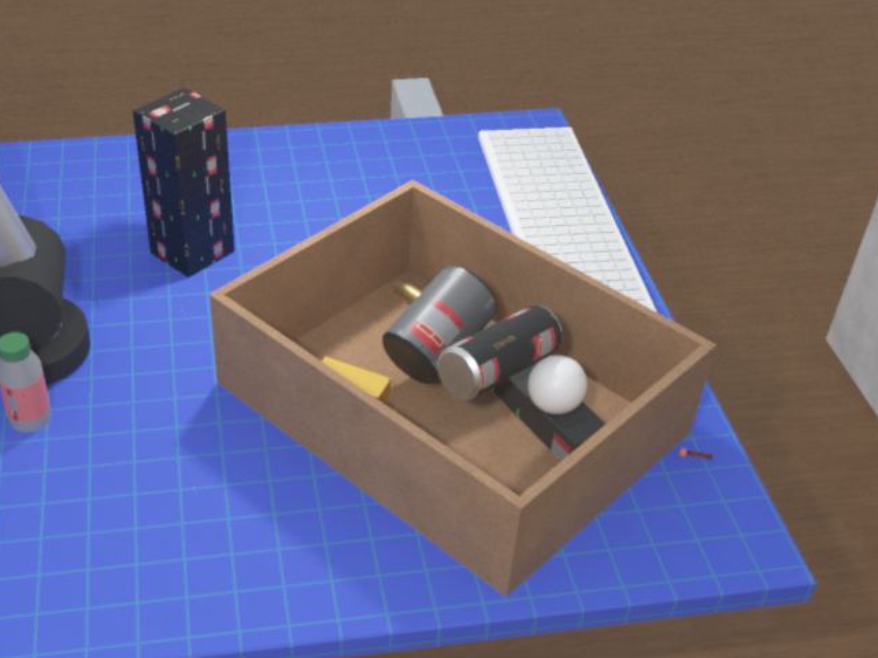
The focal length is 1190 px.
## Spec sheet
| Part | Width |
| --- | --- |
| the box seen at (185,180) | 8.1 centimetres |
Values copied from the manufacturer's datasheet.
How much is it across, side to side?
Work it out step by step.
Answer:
Actual span = 8.1 cm (your figure)
No estimate is needed, so the answer is 8.1 cm.
